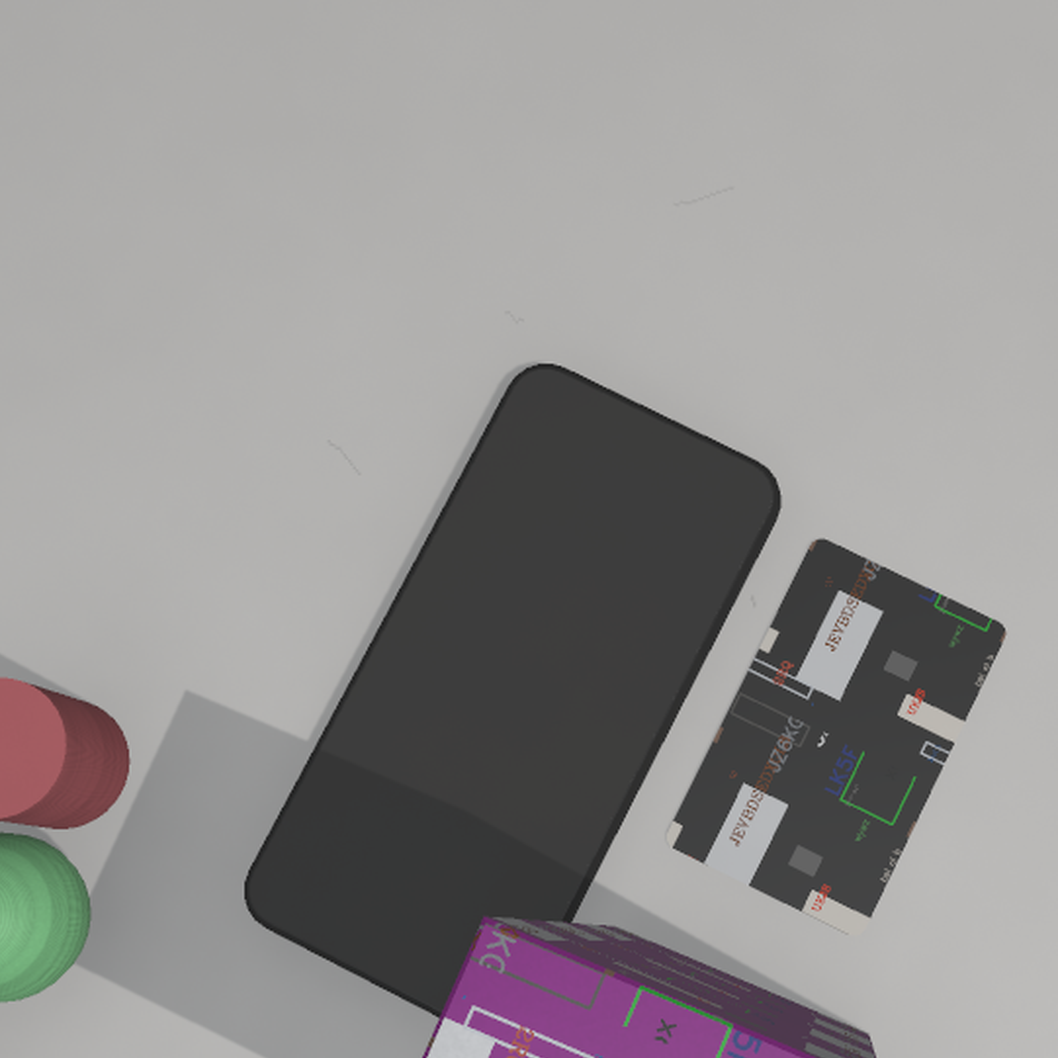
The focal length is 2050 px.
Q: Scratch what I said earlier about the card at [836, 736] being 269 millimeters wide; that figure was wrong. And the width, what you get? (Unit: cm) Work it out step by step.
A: Depth ≈ 50.7 cm
Endpoints: (740, 687), (934, 784)
Span in the image = √((934 − 740)² + (784 − 687)²) = 217 px
Physical span = depth × span in the image ÷ focal length = 50.7 × 217 ÷ 2050 = 5.4 cm
